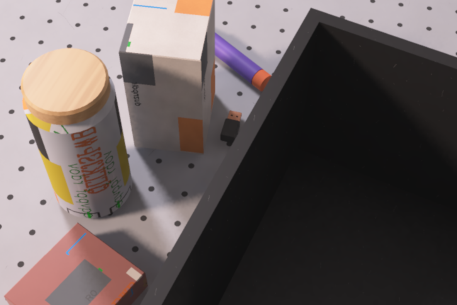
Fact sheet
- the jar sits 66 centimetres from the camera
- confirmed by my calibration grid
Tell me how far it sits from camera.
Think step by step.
Distance from the camera ~ 66.0 cm (from the question)
So the depth is 66.0 cm.
